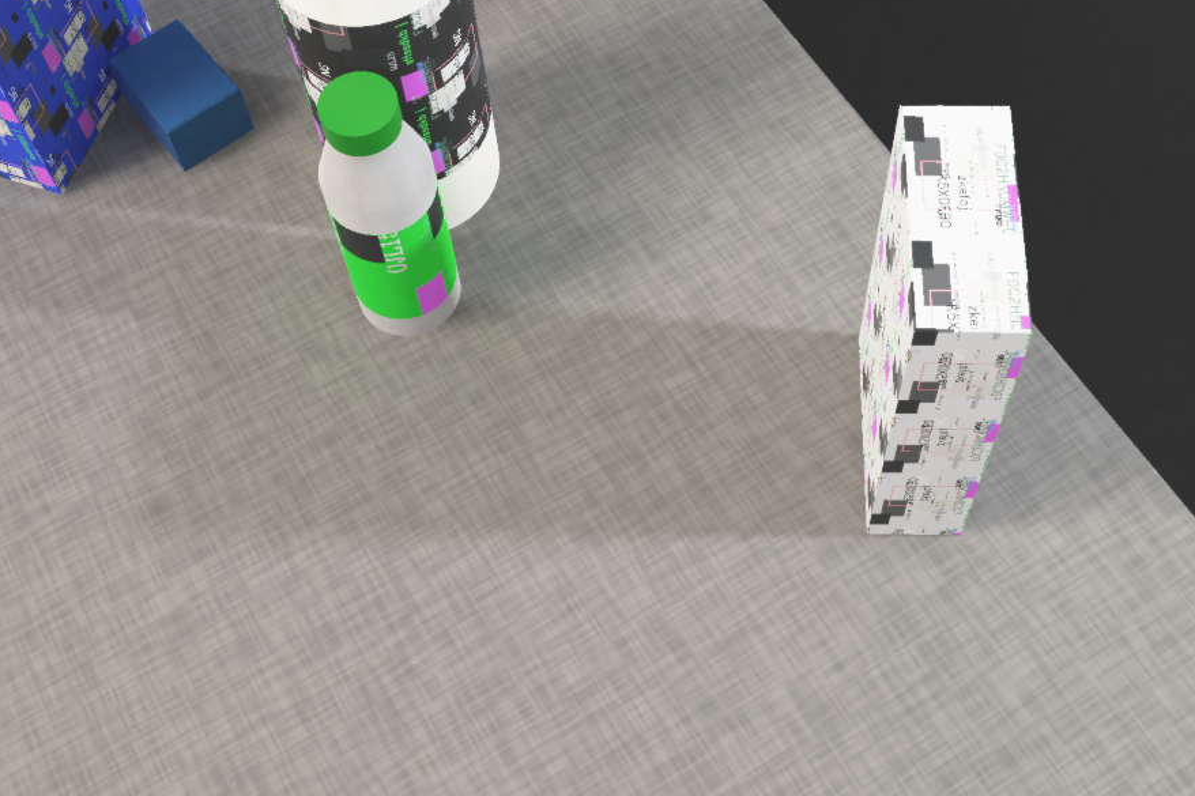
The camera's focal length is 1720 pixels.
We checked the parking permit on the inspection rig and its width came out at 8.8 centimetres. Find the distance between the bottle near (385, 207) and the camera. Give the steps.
Actual span ~ 4.4 cm
Opposite edges: (331, 220), (437, 186)
Span in pixels = sqrt((437 - 331)**2 + (220 - 186)**2) = 111 px
Depth = focal length * actual span / span in pixels = 1720 * 4.4 / 111 = 68.2 cm
